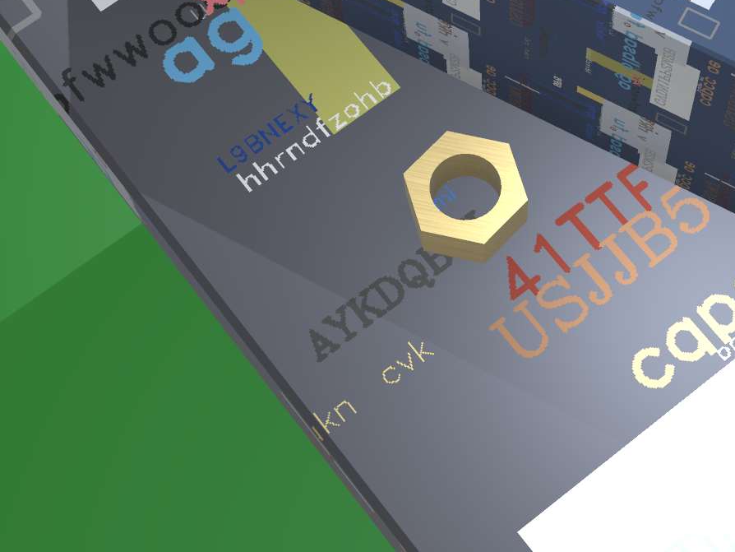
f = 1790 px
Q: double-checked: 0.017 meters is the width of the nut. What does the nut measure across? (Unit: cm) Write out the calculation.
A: True size = 1.7 cm (from the question)
No estimate is needed, so the answer is 1.7 cm.
